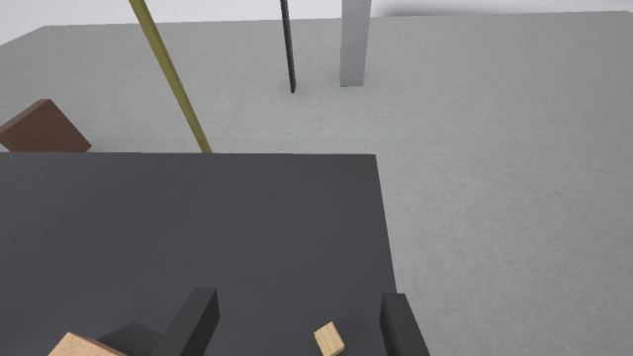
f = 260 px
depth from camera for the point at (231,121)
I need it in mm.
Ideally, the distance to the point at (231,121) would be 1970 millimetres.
2211
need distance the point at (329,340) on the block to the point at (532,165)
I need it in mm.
2021
